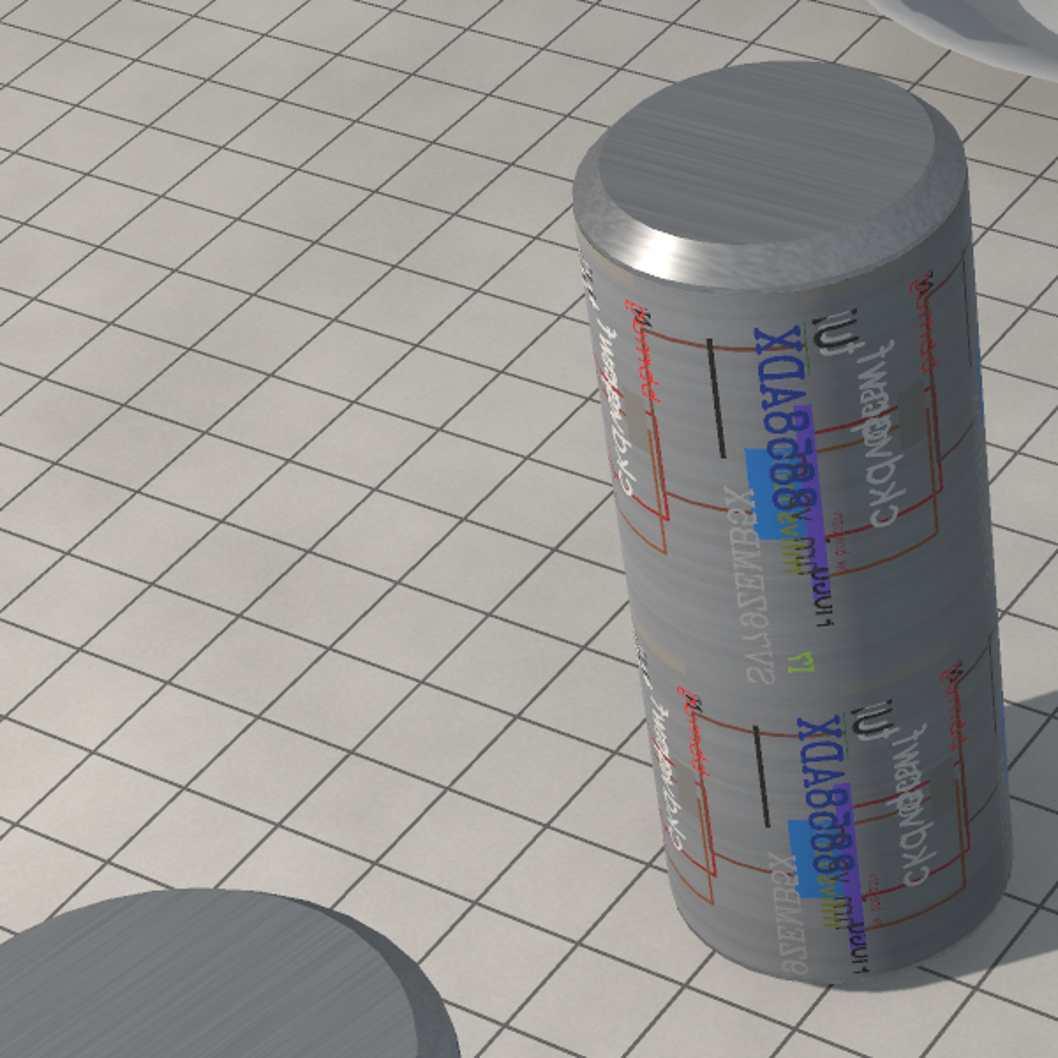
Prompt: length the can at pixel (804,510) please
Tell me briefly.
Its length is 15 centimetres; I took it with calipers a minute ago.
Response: 15 centimetres.

